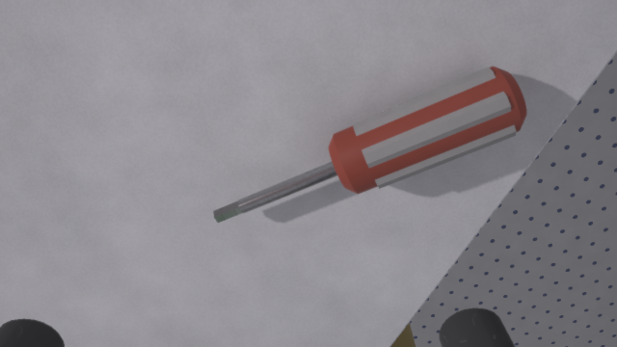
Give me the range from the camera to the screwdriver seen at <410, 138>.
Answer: 0.128 m.
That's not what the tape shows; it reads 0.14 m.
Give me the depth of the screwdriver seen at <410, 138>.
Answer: 0.14 m.
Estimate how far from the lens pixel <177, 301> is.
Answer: 0.205 m.
